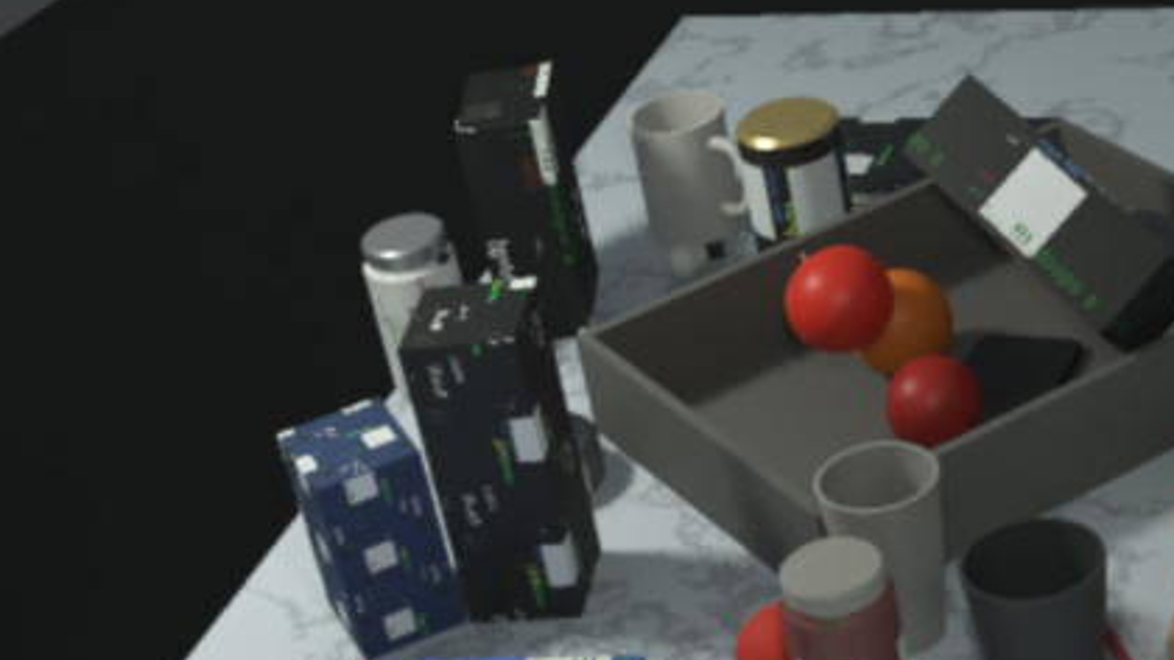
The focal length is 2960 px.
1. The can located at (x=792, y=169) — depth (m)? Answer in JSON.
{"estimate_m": 2.07}
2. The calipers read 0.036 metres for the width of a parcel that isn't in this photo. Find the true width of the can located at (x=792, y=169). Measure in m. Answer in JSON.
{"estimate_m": 0.07}
